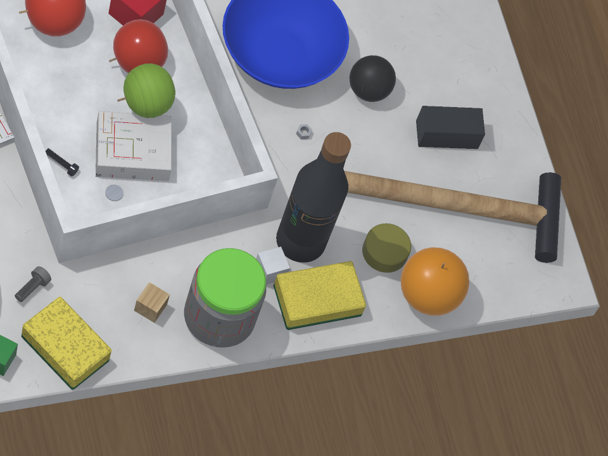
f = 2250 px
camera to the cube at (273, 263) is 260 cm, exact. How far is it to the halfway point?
130 cm

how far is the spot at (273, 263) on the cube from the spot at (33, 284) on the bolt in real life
about 28 cm

